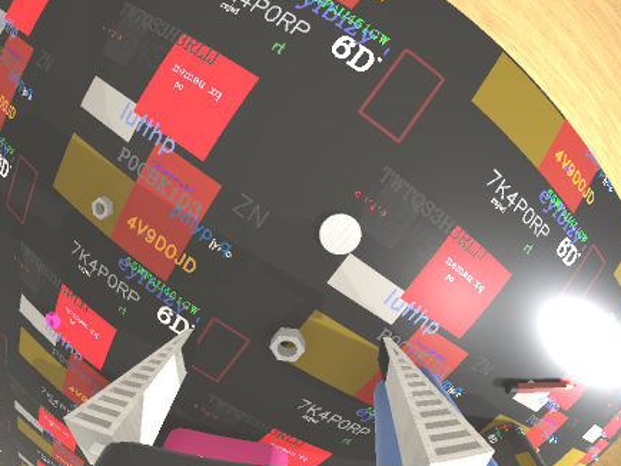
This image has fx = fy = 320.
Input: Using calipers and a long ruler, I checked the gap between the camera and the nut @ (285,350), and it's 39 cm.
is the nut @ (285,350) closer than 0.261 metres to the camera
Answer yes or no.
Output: no
